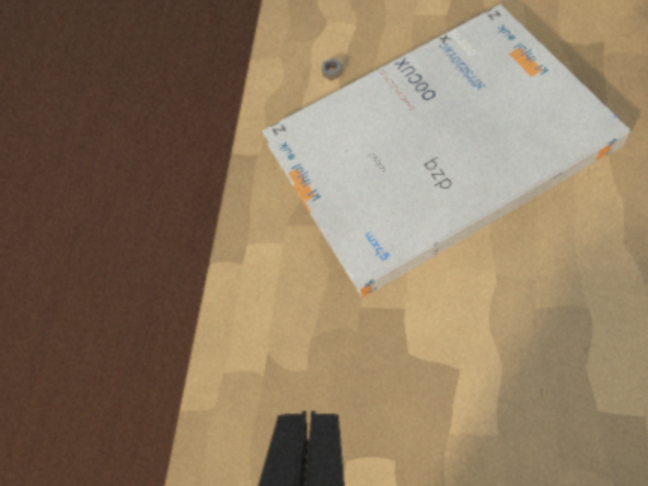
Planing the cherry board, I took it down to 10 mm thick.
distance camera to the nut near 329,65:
416 mm
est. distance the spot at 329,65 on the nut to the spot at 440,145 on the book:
107 mm
